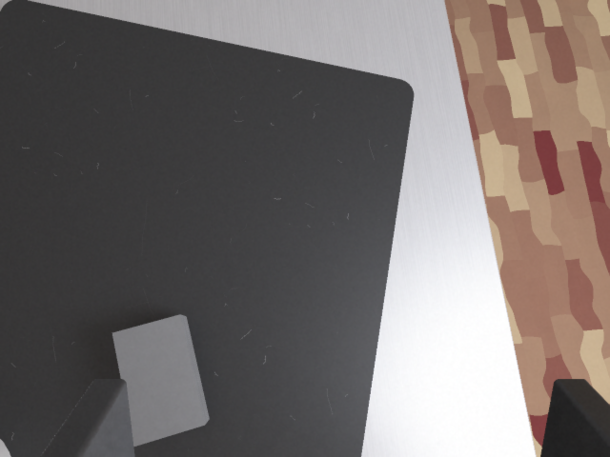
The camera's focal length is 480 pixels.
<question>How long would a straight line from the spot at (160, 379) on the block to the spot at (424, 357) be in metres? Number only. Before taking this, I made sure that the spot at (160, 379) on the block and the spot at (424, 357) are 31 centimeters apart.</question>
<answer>0.31</answer>
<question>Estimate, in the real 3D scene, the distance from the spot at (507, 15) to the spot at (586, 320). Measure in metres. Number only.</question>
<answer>1.148</answer>
